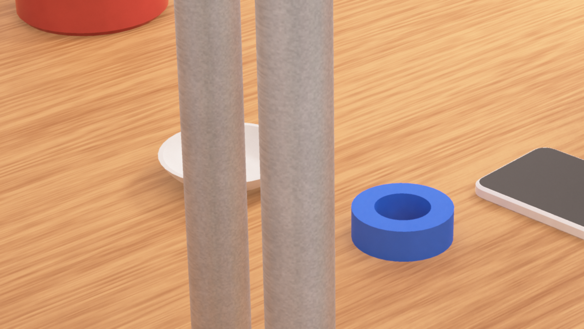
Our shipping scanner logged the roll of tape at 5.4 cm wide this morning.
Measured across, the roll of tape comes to 5.4 cm.
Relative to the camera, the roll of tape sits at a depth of 86.3 cm.
